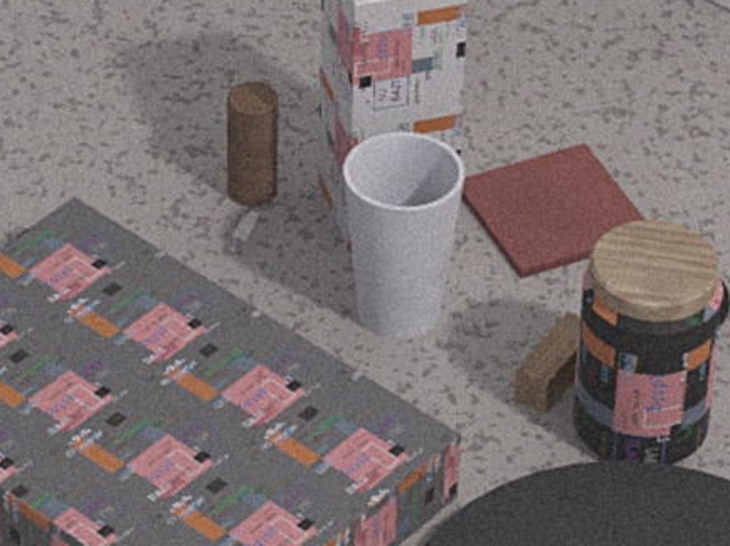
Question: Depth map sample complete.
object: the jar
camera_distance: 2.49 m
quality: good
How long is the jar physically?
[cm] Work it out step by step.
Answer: Depth ≈ 249.0 cm, as given
Endpoints: (638, 461), (657, 220)
Apparent size = √((657 - 638)² + (461 - 220)²) = 242 px
Focal length ≈ 3730 px
True size = depth · apparent size / focal length = 249.0 · 242 / 3730 = 16.2 cm
